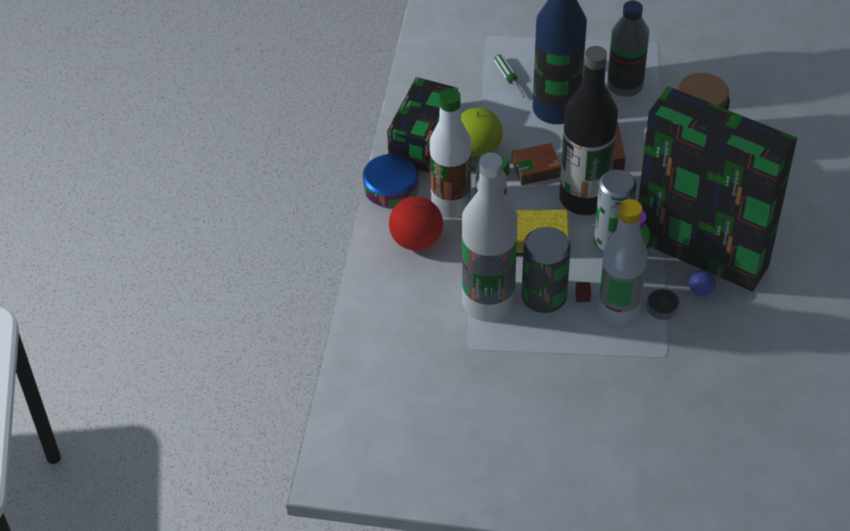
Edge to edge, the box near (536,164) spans 0.07 m.
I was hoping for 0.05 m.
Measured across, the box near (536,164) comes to 0.07 m.
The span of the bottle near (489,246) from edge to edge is 0.07 m.
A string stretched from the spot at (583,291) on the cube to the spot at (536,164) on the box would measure 0.25 m.
